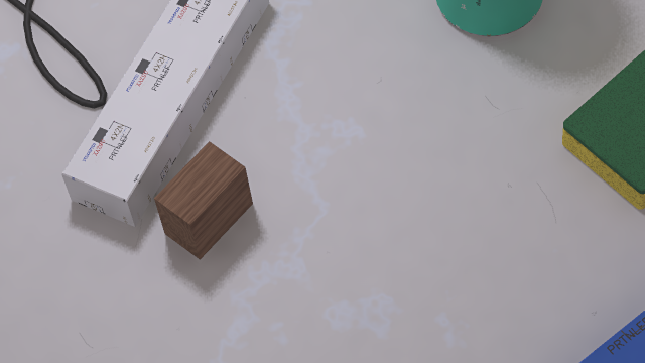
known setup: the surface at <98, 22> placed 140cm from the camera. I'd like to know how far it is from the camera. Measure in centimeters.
140 centimeters
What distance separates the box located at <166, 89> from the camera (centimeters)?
around 133 centimeters
